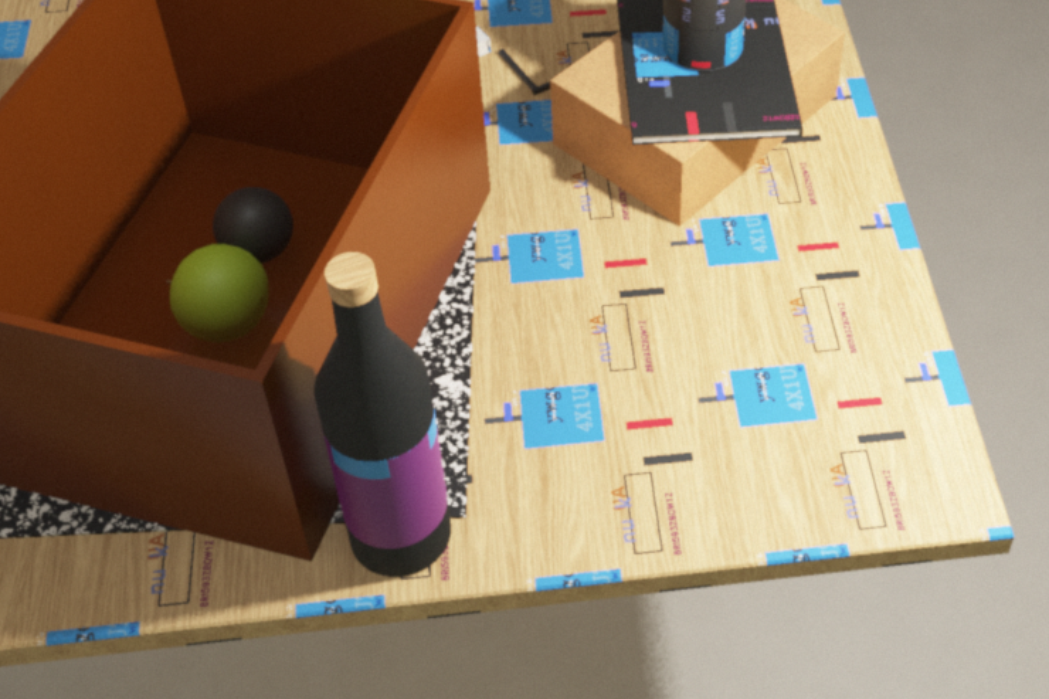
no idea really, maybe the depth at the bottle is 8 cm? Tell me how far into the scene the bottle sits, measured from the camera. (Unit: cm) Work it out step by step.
True span ≈ 7.3 cm
Endpoints: (320, 423), (432, 405)
Span in pixels = √((432 - 320)² + (423 - 405)²) = 113 px
Focal length ≈ 1550 px
Depth = focal length × true span / span in pixels = 1550 × 7.3 / 113 = 100.1 cm
